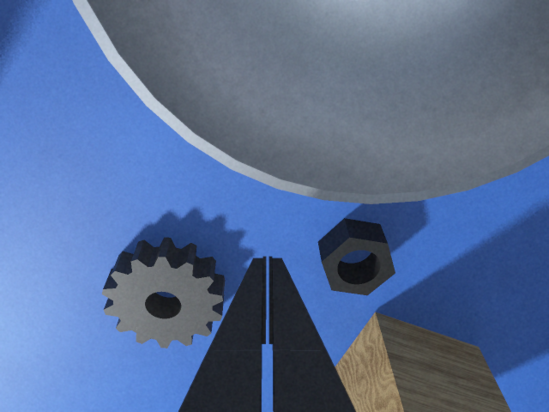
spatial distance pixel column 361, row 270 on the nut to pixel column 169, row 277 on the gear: 0.076 metres
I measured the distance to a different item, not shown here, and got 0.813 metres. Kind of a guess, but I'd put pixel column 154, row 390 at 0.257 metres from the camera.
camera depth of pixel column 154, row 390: 0.243 metres
